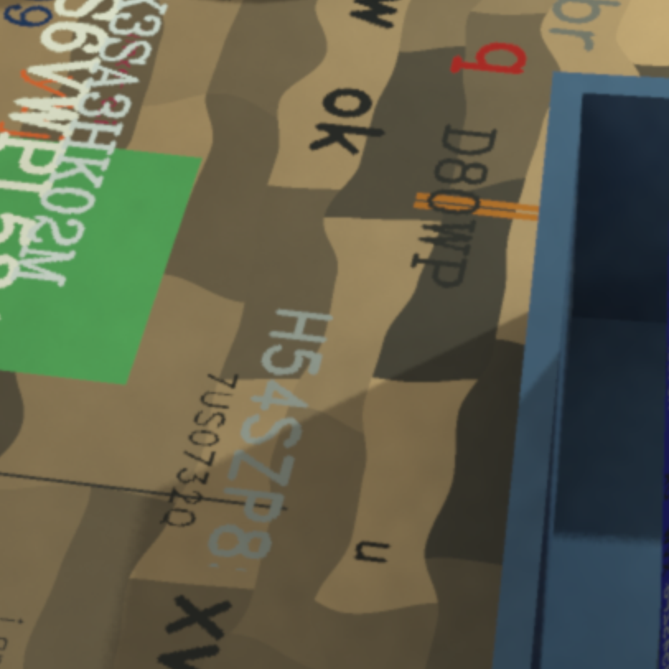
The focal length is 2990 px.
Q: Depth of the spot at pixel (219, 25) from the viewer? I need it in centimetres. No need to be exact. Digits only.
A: 84
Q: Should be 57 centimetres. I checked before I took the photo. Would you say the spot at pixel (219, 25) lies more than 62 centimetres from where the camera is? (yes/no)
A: no
